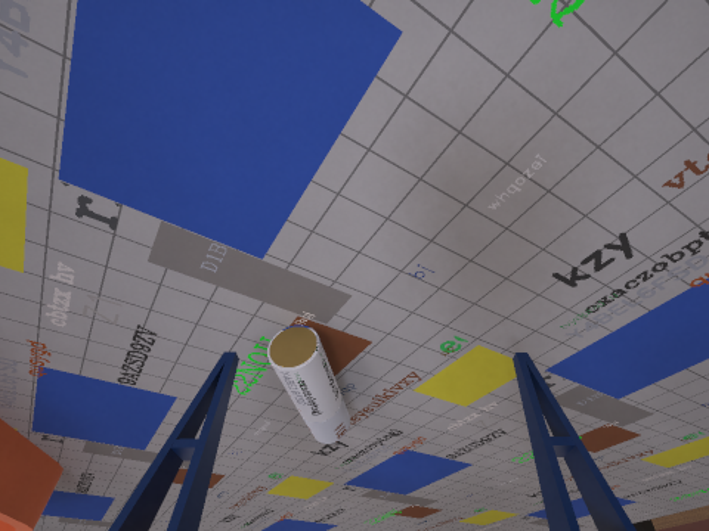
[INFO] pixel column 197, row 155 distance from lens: 10.2 cm
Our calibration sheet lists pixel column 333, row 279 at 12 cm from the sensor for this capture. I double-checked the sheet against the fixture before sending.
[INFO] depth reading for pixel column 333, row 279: 12 cm
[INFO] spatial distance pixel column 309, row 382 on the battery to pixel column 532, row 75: 10.5 cm
